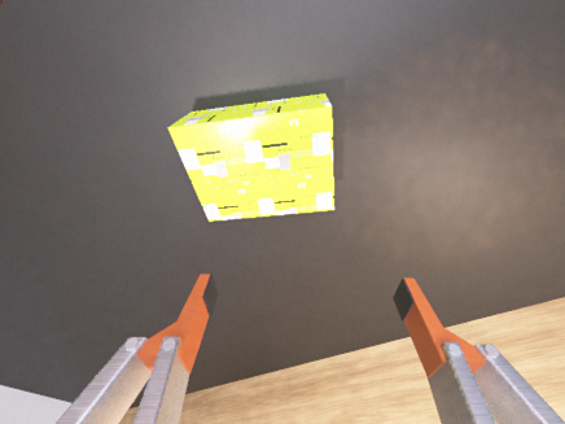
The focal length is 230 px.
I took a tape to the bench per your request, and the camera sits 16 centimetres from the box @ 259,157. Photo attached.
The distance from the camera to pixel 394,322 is 36.4 centimetres.
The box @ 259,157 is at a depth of 16 centimetres.
